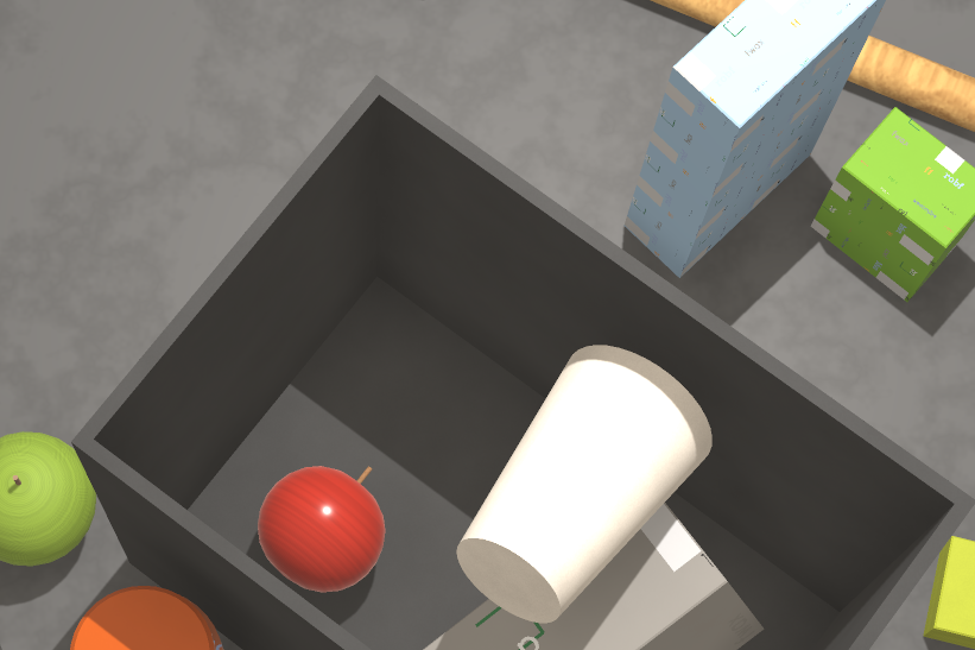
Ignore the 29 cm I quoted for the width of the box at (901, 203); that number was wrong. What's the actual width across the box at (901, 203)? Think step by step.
Distance: about 104.4 cm
Edge pixels: (847, 161), (955, 246)
Span in the image = sqrt((955 - 847)^2 + (246 - 161)^2) = 137 px
Focal length: about 2180 px
Real span = distance * span in the image / focal length = 104.4 * 137 / 2180 = 6.6 cm
